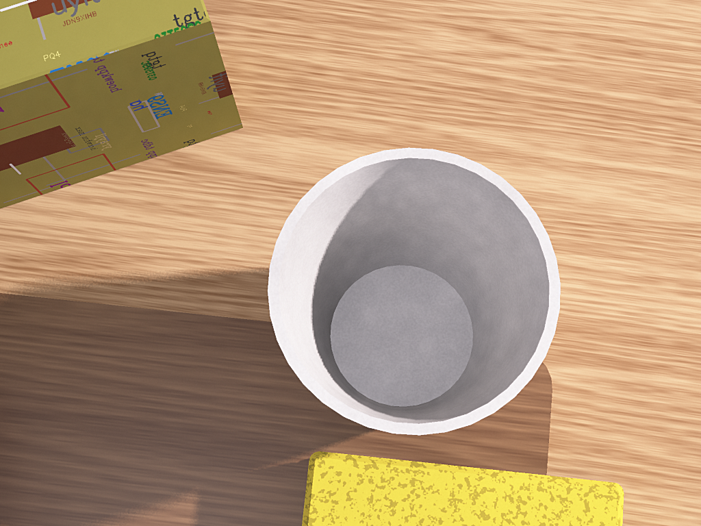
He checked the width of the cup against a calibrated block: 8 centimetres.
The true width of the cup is 8 centimetres.
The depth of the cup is 38.5 centimetres.
